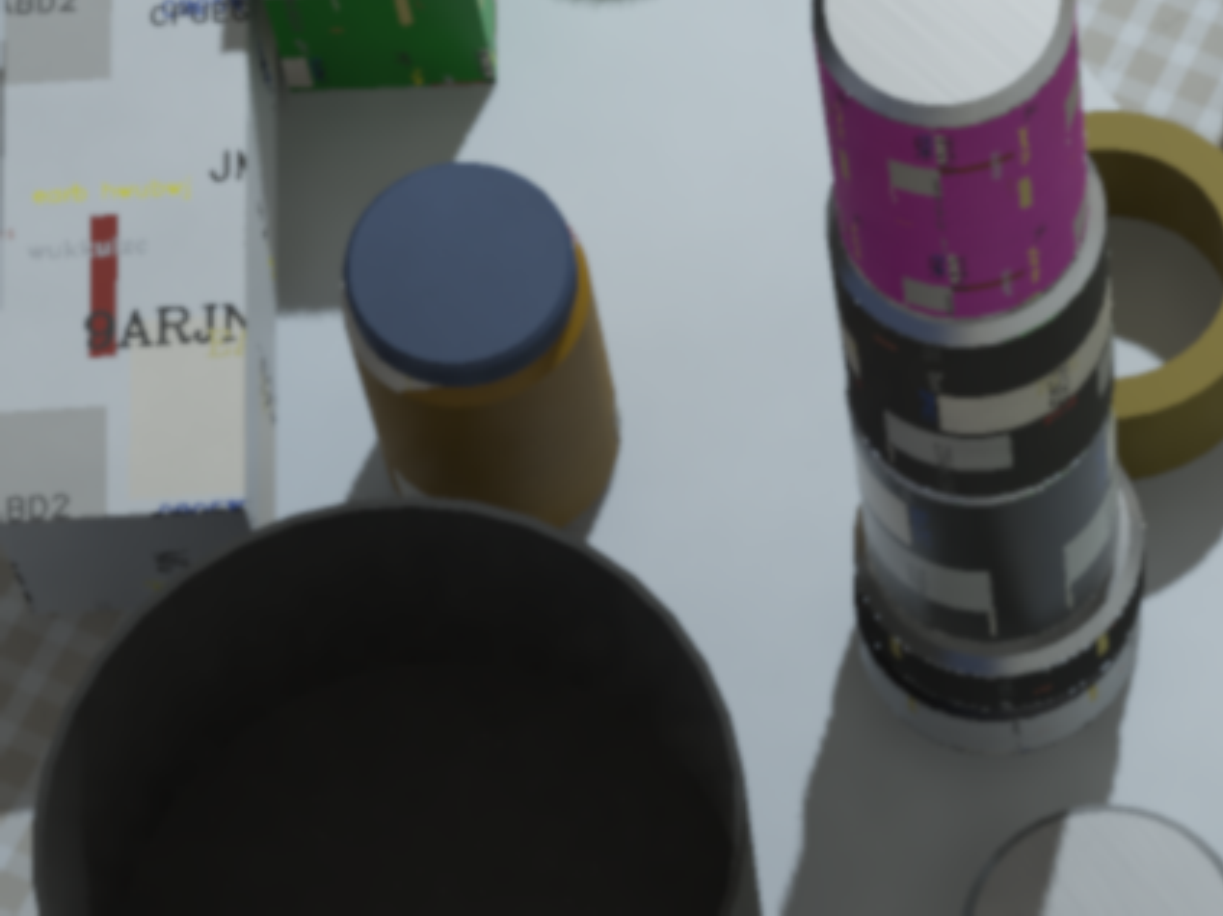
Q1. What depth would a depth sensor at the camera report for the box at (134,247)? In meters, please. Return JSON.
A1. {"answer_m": 2.09}

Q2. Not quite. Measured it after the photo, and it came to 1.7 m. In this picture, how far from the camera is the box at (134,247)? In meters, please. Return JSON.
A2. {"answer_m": 1.7}

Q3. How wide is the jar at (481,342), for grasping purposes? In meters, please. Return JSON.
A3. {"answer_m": 0.06}

